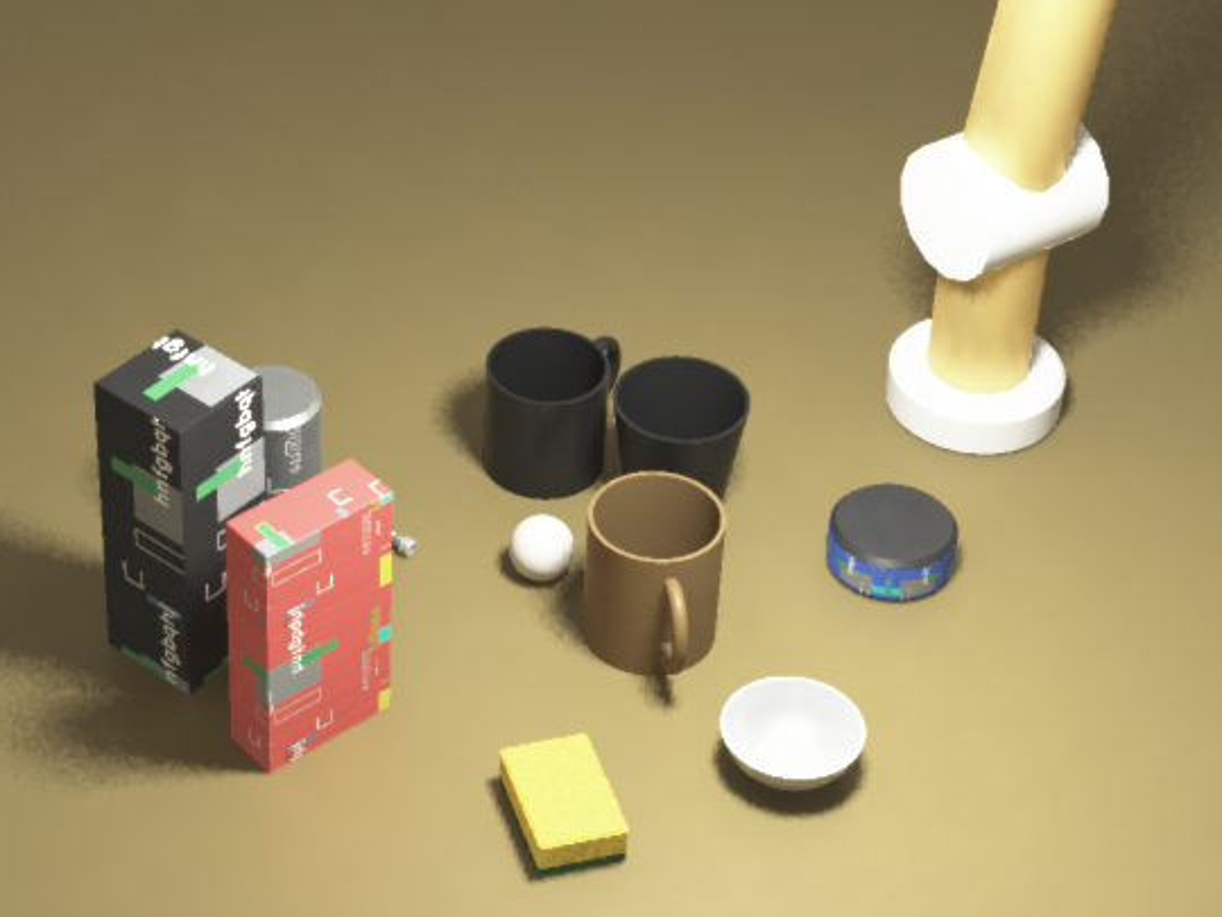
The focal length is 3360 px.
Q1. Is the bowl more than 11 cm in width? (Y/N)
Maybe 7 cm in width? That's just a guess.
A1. N

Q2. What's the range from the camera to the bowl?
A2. 210 cm

